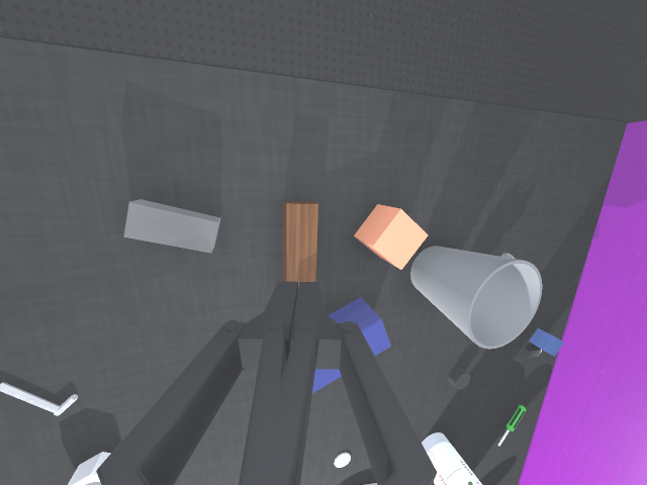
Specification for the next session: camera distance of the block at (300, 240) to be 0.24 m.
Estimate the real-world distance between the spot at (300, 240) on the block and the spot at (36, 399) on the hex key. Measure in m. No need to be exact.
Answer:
0.27 m
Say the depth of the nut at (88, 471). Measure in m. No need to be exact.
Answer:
0.23 m
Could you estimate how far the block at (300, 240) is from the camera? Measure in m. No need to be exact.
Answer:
0.23 m
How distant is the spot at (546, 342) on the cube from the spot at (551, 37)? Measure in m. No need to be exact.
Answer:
1.6 m
